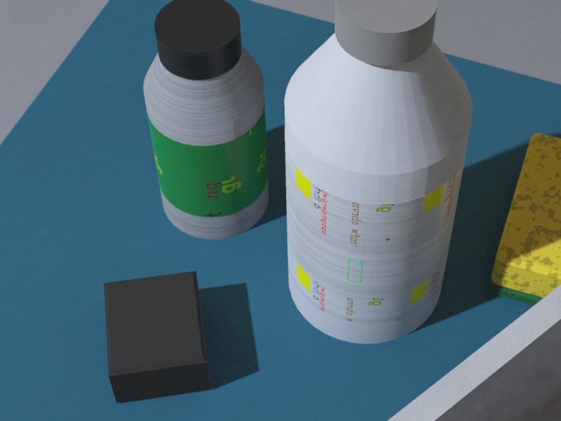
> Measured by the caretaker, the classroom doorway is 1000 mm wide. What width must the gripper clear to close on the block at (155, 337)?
about 35 mm
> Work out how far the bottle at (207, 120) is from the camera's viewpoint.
about 383 mm
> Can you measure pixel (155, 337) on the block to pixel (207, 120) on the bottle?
about 80 mm
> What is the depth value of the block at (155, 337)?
about 382 mm
